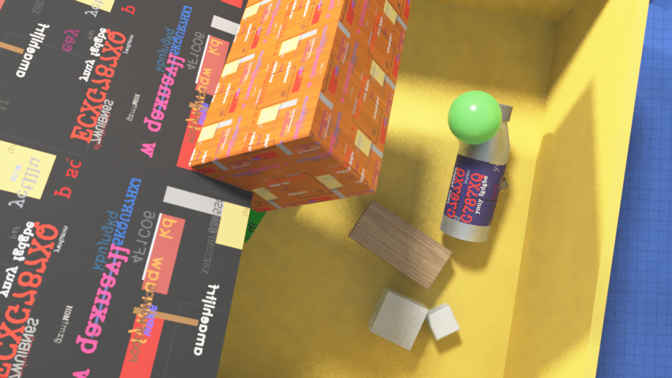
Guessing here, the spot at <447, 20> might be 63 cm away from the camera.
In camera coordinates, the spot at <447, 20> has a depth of 57 cm.
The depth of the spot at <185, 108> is 38 cm.
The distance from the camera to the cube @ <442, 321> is 54 cm.
